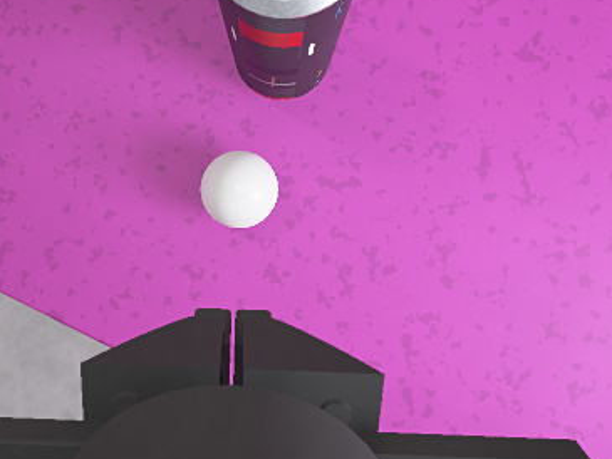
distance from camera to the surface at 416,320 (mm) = 305
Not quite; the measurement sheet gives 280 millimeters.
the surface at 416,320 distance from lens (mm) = 280
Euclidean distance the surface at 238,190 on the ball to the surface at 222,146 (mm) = 45
